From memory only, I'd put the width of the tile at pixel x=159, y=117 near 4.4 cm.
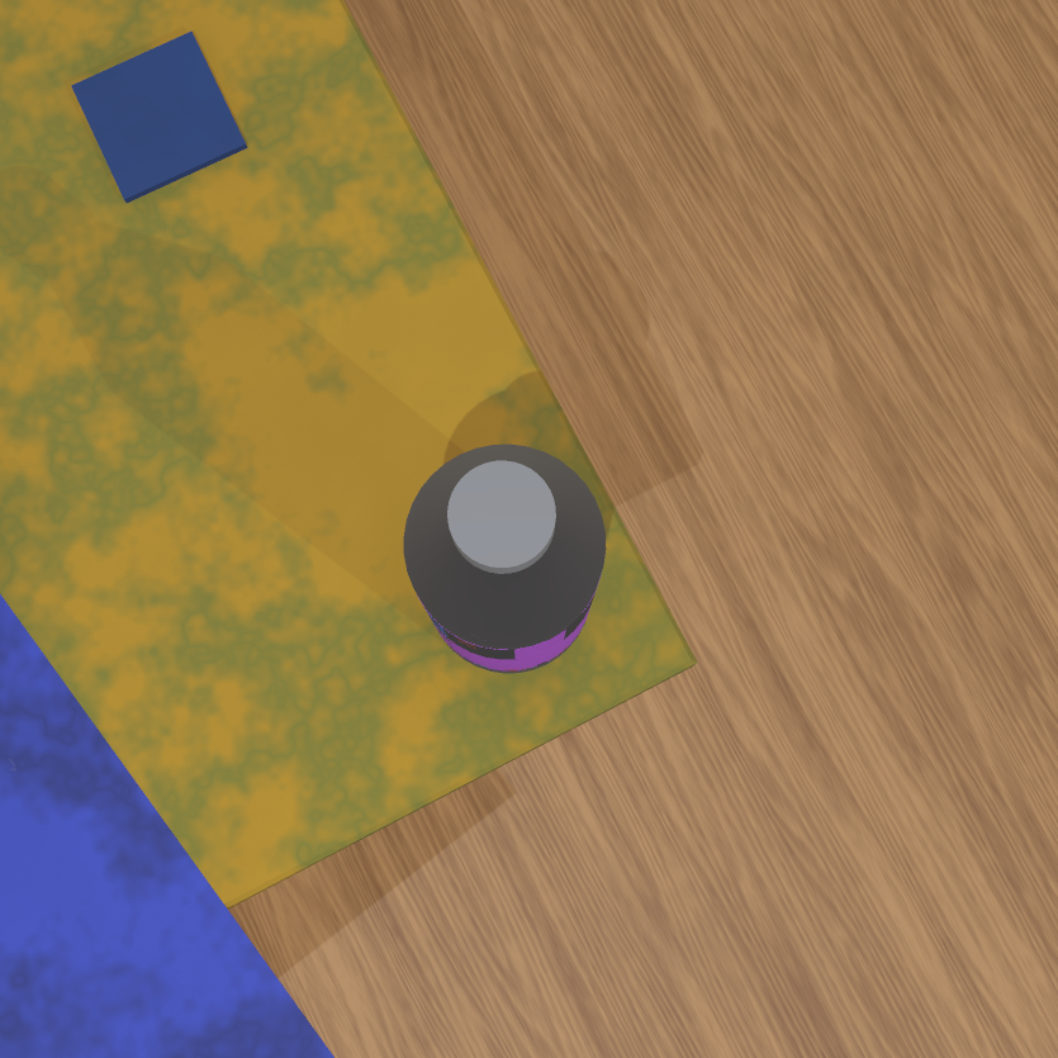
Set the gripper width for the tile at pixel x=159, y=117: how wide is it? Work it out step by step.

Distance from the camera ≈ 68.4 cm
Edges: (99, 144), (219, 89)
Size in pixels = √((219 − 99)² + (144 − 89)²) = 132 px
Focal length ≈ 1710 px
Actual size = distance from the camera × size in pixels ÷ focal length = 68.4 × 132 ÷ 1710 = 5.3 cm
